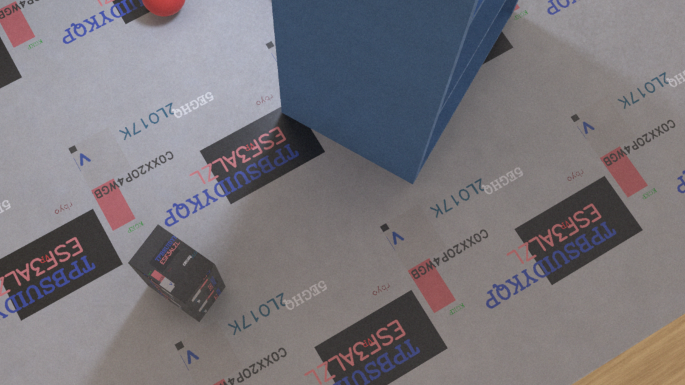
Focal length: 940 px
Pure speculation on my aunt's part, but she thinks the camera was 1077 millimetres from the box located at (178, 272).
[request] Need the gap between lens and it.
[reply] 1169 millimetres
